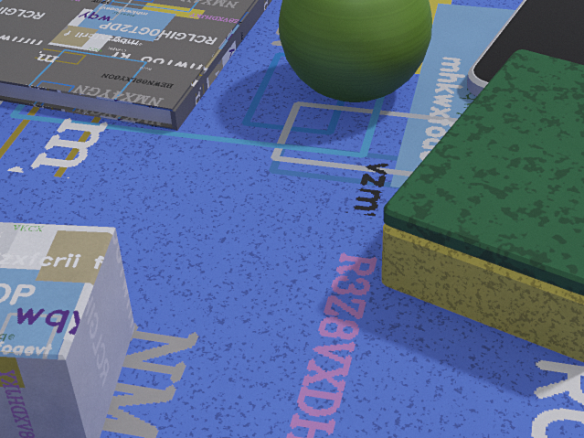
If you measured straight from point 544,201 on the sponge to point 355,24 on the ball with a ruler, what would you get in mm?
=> 99 millimeters.
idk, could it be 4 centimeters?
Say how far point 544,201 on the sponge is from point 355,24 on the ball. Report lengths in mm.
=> 99 millimeters.
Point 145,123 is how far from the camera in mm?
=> 369 millimeters.
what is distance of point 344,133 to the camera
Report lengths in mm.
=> 361 millimeters.
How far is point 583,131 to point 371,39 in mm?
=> 80 millimeters.
